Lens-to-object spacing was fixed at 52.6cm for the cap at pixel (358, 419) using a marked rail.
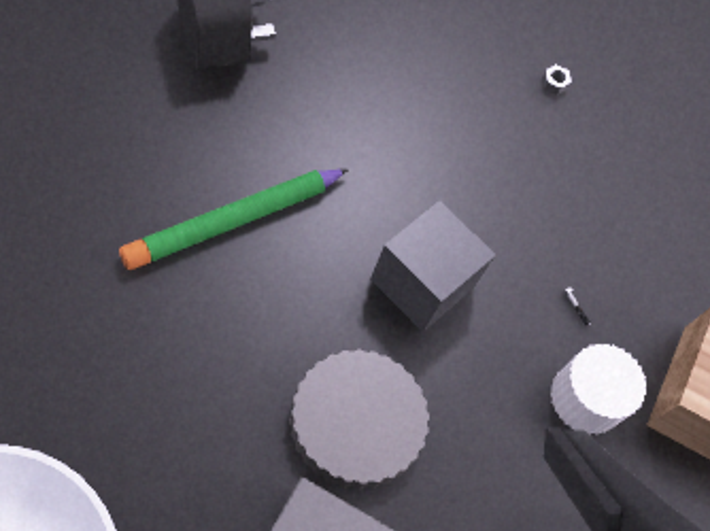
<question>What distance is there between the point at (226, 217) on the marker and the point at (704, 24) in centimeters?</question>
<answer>39.4</answer>
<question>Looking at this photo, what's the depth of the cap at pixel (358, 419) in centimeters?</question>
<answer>52.6</answer>
